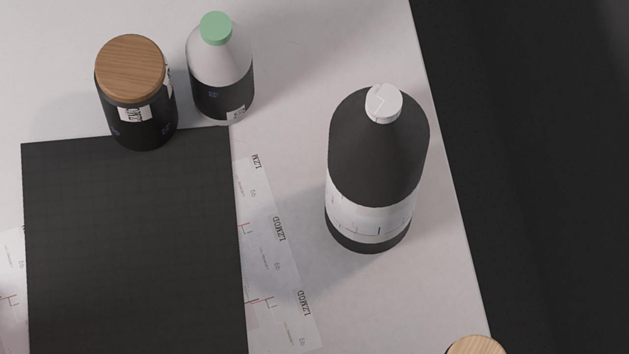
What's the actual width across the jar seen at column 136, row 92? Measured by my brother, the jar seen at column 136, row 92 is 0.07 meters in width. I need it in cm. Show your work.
True size ≈ 7.0 cm, as given
There's nothing to calculate: the width is 7.0 cm.
